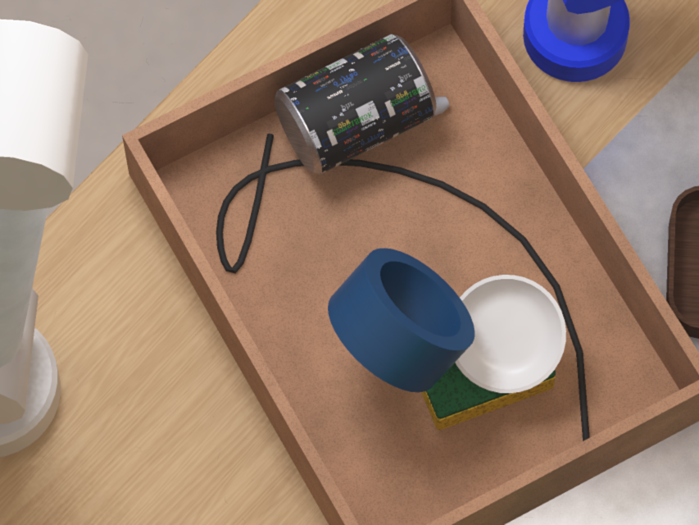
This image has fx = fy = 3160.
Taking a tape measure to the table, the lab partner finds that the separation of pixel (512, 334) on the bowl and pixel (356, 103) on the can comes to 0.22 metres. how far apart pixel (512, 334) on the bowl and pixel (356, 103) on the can 0.22 metres.
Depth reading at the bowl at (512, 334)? Around 2.45 metres.
